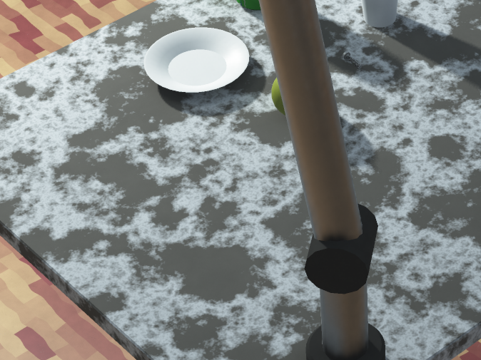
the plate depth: 2.5 m
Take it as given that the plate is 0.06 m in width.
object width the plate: 0.06 m
